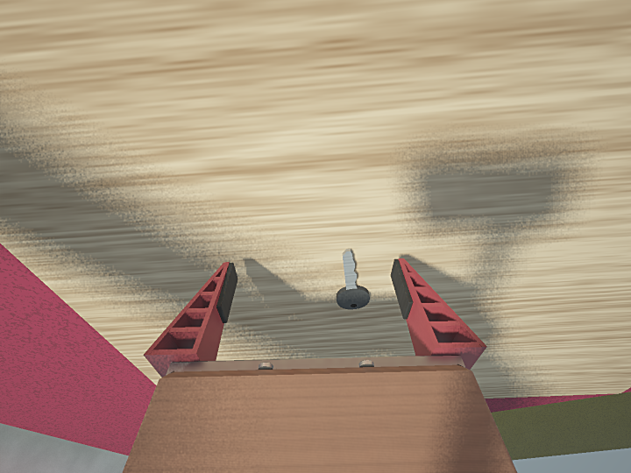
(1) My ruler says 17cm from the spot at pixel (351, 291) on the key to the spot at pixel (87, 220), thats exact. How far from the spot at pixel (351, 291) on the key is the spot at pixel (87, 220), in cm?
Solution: 17cm.
